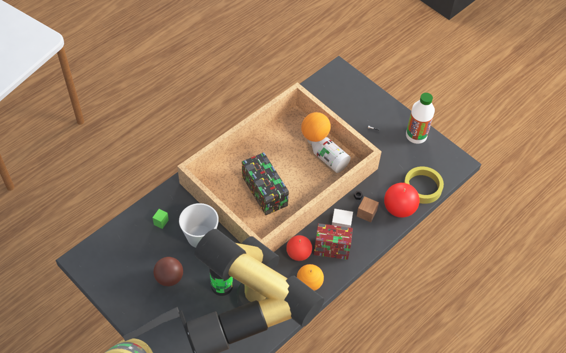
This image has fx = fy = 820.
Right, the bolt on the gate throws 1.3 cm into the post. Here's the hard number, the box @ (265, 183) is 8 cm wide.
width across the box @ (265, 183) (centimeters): 8
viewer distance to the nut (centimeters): 205
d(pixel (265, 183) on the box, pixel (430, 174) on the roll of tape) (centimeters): 43
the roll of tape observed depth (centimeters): 207
